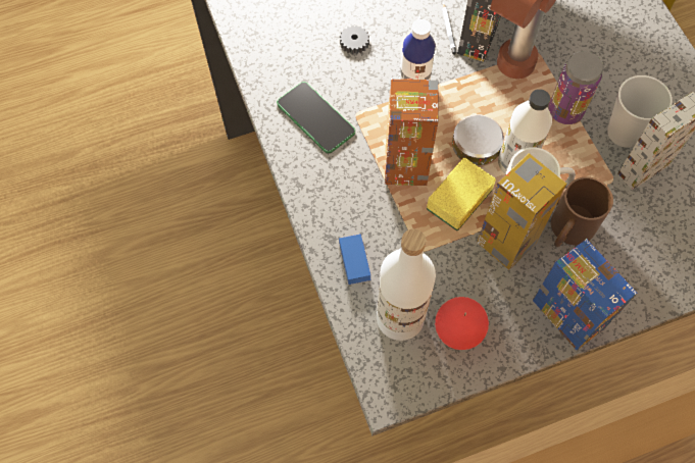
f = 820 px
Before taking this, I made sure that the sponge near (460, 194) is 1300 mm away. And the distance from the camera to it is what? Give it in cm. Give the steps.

Distance ≈ 130.0 cm, as given
Answer: 130.0 cm
